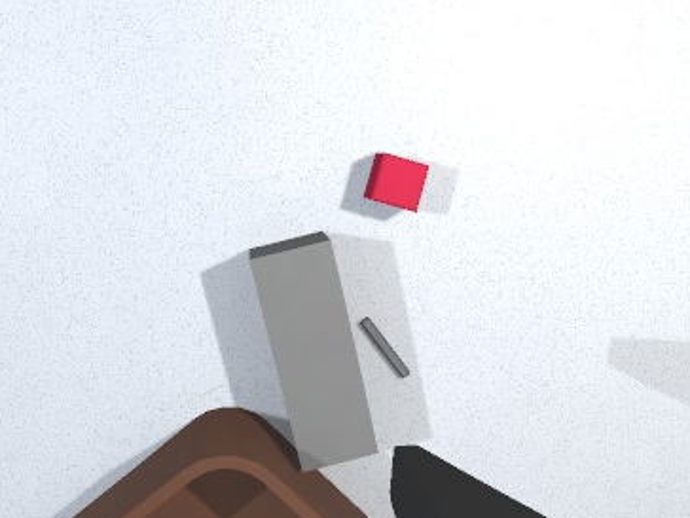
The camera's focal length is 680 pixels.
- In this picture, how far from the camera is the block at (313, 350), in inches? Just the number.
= 13.3
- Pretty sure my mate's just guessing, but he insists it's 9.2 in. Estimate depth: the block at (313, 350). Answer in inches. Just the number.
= 13.3
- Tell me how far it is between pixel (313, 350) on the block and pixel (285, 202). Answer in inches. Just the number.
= 3.2
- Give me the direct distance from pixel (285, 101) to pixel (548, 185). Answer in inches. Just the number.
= 6.3
